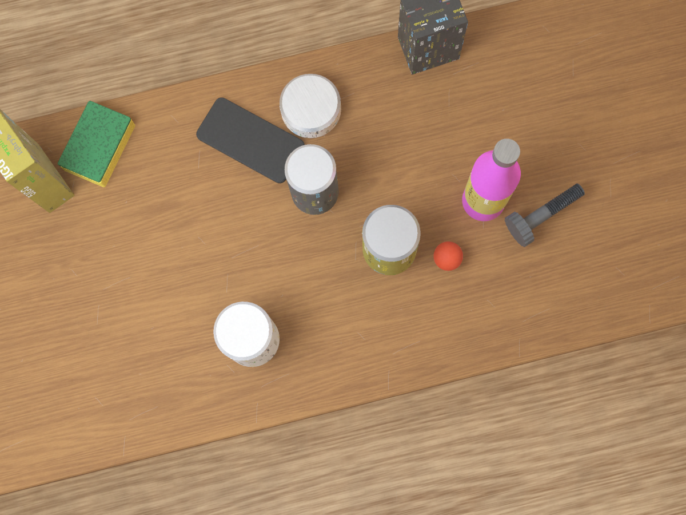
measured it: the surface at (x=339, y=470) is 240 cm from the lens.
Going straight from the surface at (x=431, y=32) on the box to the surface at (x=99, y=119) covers 56 cm.
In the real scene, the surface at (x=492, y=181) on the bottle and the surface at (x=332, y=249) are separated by 31 cm, point to point.
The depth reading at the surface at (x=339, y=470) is 240 cm.
